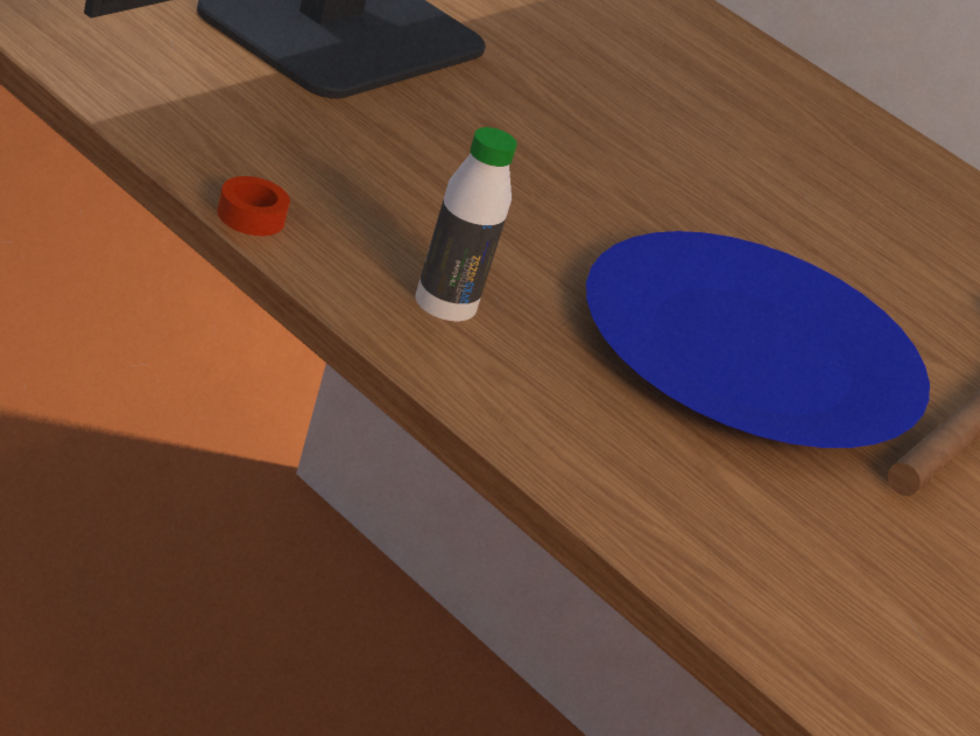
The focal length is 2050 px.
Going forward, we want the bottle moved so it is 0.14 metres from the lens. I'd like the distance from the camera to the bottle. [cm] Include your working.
True size ≈ 4.4 cm
Endpoints: (439, 214), (500, 233)
Size in the image = √((500 - 439)² + (233 - 214)²) = 64 px
Depth = focal length · true size / size in the image = 2050 · 4.4 / 64 = 140.9 cm
